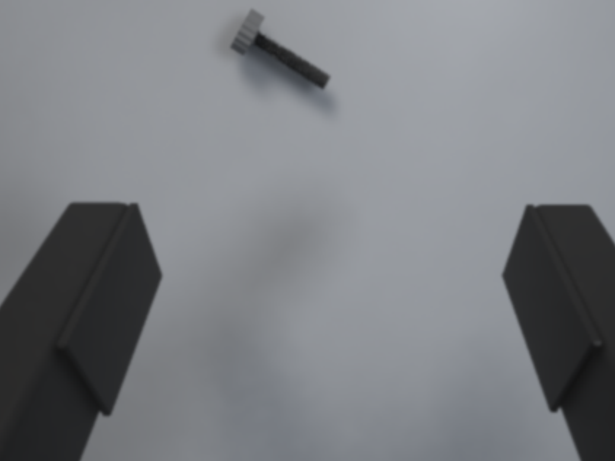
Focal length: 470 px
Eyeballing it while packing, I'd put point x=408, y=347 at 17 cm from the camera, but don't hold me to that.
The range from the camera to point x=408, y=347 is 18 cm.
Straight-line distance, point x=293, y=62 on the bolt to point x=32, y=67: 7 cm.
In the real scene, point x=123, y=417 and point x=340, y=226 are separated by 10 cm, point to point.
